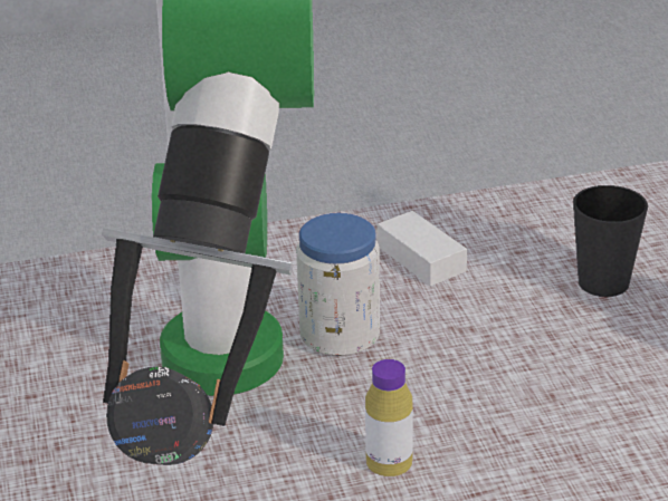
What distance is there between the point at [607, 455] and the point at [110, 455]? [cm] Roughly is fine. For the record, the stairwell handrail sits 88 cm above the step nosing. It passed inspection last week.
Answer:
46 cm
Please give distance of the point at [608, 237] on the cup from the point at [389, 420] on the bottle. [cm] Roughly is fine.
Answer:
36 cm
